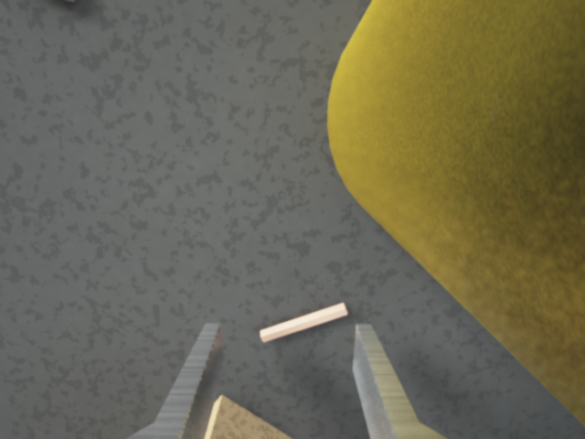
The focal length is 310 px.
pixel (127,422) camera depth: 14 cm
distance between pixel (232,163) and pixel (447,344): 12 cm
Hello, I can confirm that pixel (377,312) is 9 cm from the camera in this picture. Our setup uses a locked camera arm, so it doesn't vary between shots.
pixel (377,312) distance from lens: 9 cm
